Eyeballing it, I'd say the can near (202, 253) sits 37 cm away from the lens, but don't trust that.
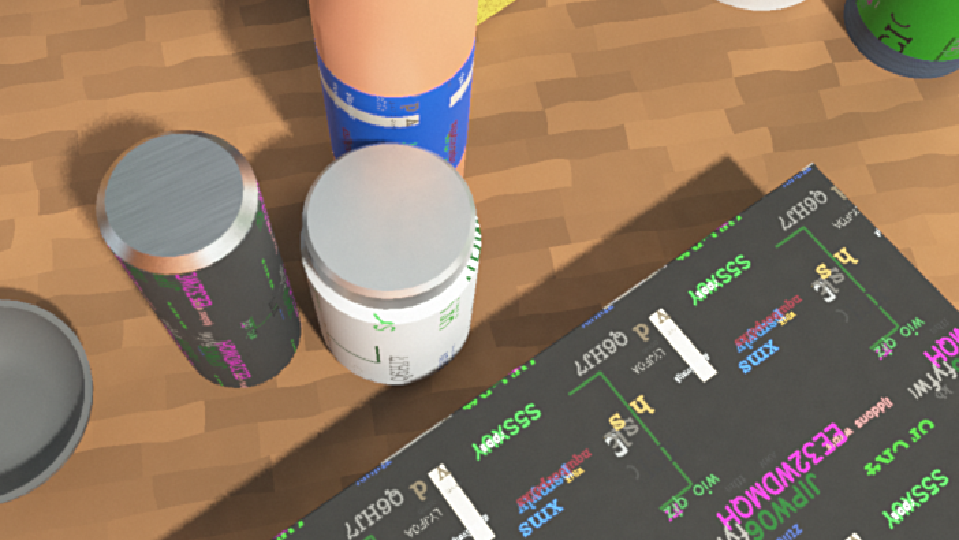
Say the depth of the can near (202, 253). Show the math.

True size ≈ 5.0 cm
Endpoints: (147, 298), (268, 217)
Size in the image = sqrt((268 - 147)^2 + (298 - 217)^2) = 146 px
Focal length ≈ 980 px
Distance = focal length * true size / size in the image = 980 * 5.0 / 146 = 33.6 cm
